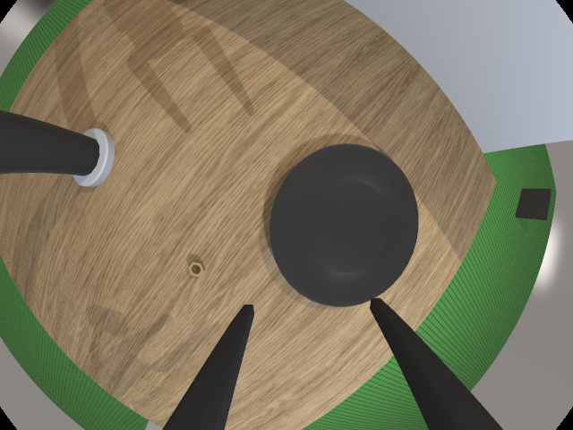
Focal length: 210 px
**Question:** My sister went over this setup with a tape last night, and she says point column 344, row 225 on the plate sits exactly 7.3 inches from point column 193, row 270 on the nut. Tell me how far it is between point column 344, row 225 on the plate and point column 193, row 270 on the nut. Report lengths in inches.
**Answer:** 7.3 inches.

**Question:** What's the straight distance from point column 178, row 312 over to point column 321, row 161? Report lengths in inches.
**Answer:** 10 inches.

